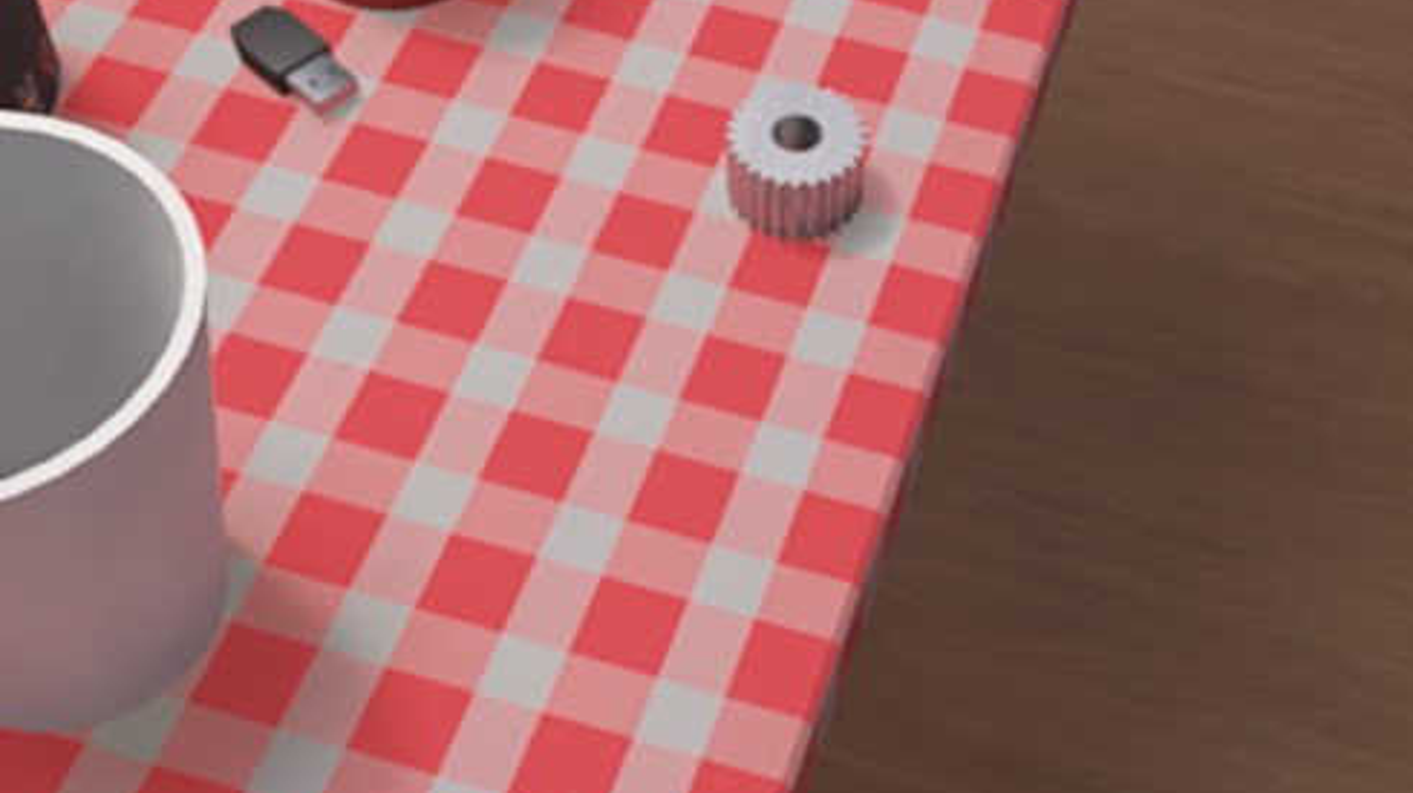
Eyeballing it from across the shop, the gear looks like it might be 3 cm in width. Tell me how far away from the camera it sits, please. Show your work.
Physical size ≈ 3.0 cm
Endpoints: (728, 164), (863, 164)
Size in pixels = 863 − 728 = 135 px
Focal length ≈ 2230 px
Depth = focal length × physical size ÷ size in pixels = 2230 × 3.0 ÷ 135 = 49.6 cm
